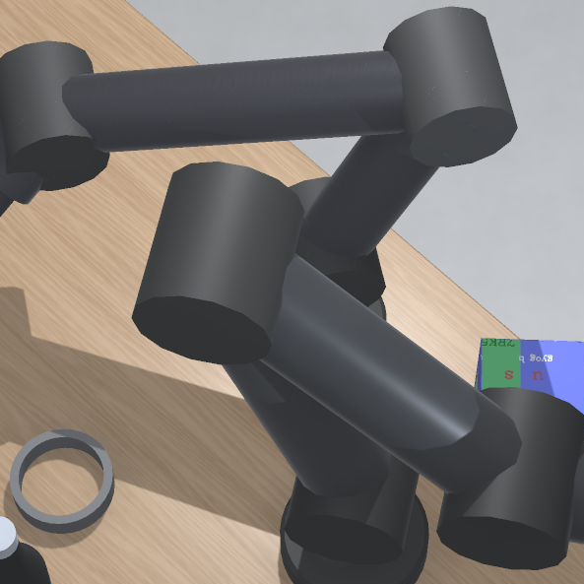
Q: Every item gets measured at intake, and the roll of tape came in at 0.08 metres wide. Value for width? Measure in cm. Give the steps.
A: True size ~ 8.0 cm (from the question)
No estimate is needed, so the answer is 8.0 cm.
